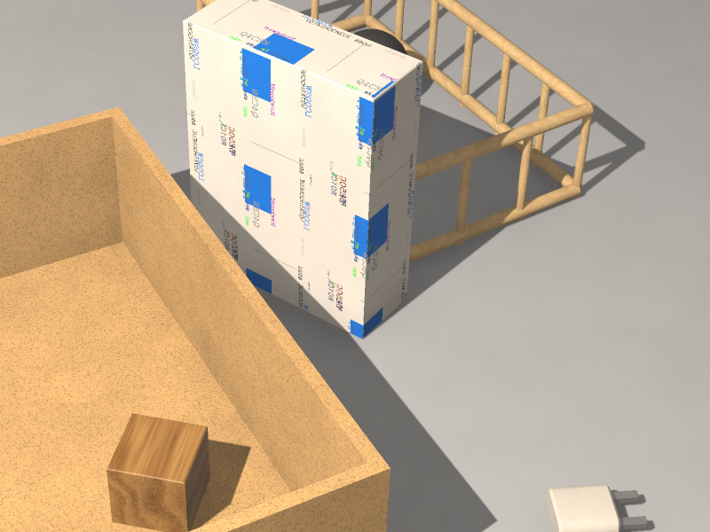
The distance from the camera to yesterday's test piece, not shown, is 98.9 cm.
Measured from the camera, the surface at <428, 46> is 136.1 cm away.
